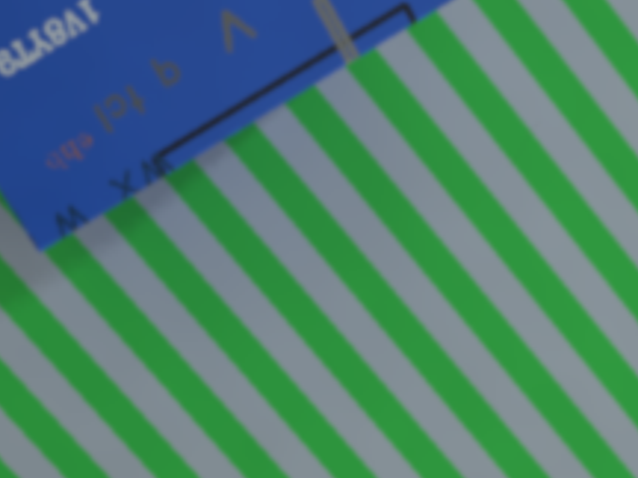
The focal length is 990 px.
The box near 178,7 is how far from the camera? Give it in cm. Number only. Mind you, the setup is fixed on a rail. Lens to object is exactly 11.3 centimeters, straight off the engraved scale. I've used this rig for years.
11.3
